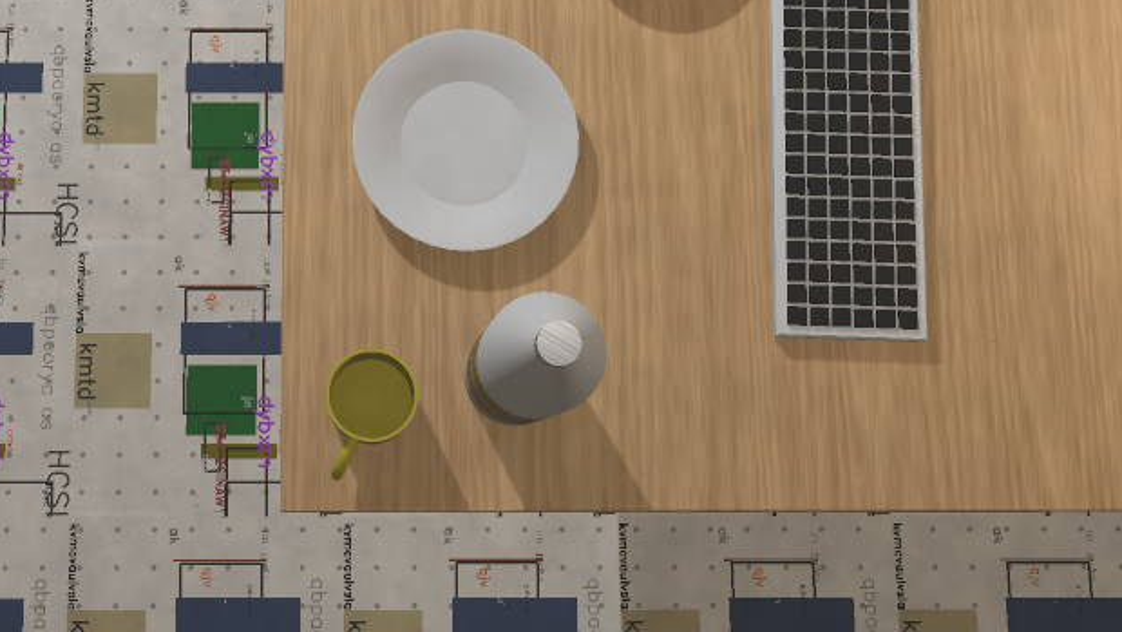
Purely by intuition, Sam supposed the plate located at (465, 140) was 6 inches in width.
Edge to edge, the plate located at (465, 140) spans 8 inches.
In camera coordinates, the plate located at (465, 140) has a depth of 55 inches.
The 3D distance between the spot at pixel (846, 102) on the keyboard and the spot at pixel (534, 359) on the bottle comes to 19 inches.
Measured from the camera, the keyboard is 54 inches away.
